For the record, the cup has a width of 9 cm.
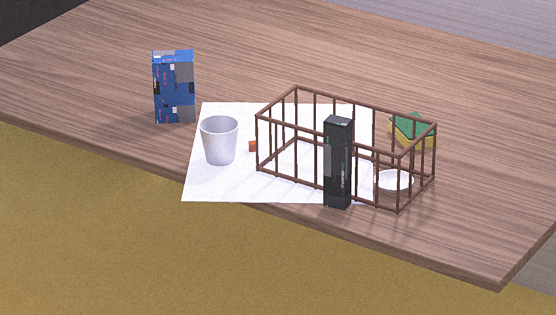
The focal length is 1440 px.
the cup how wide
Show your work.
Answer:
Physical size = 9.0 cm (as stated)
There's nothing to calculate: the width is 9.0 cm.
